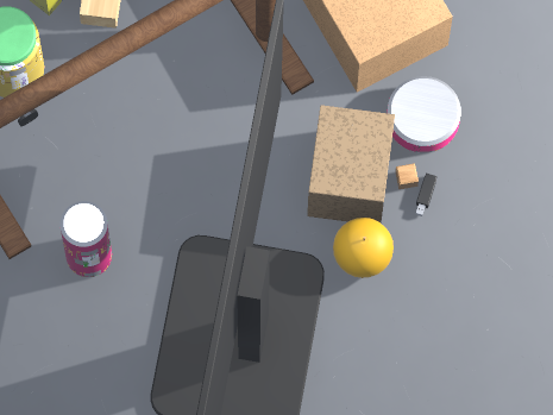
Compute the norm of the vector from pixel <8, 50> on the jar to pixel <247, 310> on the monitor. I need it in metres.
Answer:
~0.44m
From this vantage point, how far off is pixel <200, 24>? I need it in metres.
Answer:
~3.96m
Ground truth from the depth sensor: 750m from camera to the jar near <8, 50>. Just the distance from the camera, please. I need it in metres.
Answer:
750m can't be right. It looks like about 3.82m.
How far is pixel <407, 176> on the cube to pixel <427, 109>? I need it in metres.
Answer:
~0.08m
